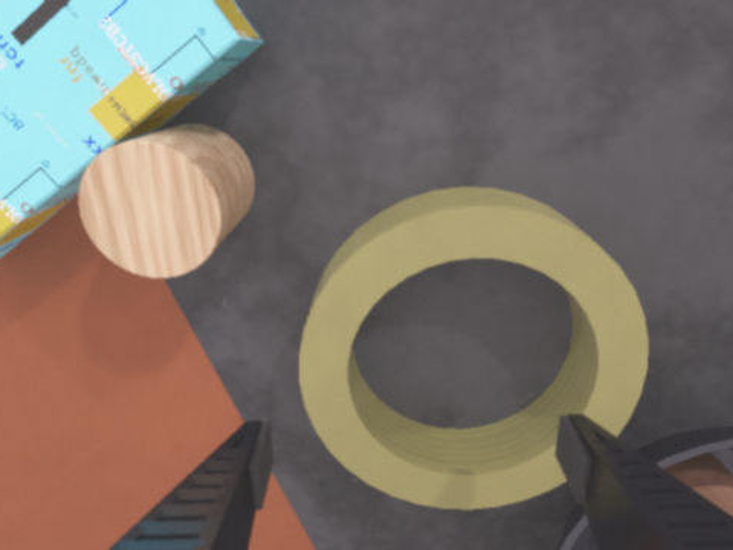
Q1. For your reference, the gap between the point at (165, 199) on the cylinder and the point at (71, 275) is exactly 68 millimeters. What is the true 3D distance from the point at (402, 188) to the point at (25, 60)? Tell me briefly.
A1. Measured in 3D, the distance from the point at (402, 188) to the point at (25, 60) is 94 millimeters.

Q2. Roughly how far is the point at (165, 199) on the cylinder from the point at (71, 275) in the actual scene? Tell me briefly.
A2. Straight-line distance, the point at (165, 199) on the cylinder to the point at (71, 275): 68 millimeters.

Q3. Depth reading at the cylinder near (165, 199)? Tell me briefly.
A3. The range from the camera to the cylinder near (165, 199) is 123 millimeters.

